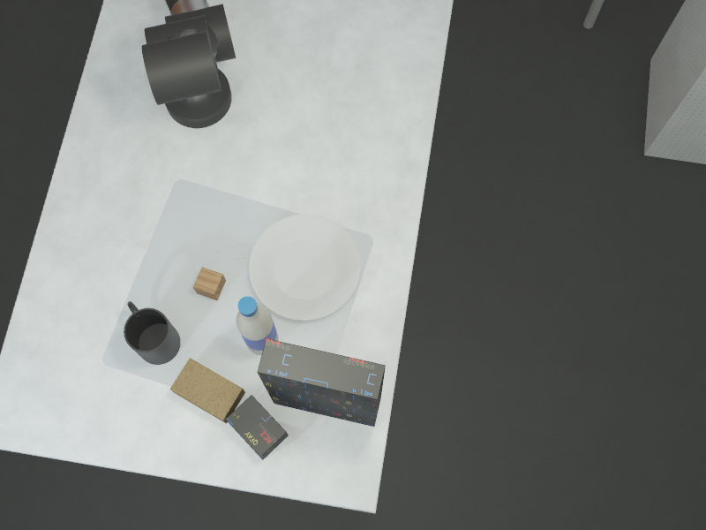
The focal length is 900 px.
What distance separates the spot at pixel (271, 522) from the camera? 2.1 m
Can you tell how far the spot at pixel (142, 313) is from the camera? 1.6 m
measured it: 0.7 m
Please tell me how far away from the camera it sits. 0.7 m
